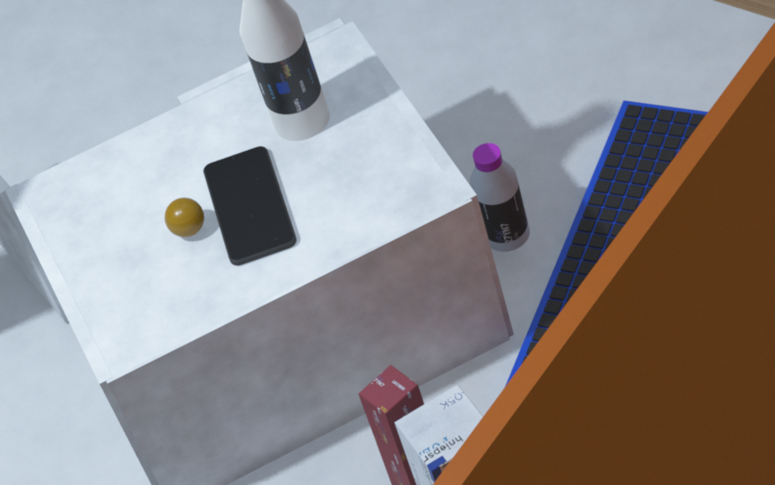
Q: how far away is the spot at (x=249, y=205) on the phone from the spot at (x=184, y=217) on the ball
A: About 0.07 m.
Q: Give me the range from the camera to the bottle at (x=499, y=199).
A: About 2.32 m.
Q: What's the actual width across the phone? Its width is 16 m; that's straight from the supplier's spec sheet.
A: It looks closer to 0.07 m, so I'd double-check that 16 m.
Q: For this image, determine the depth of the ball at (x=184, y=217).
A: About 2.16 m.
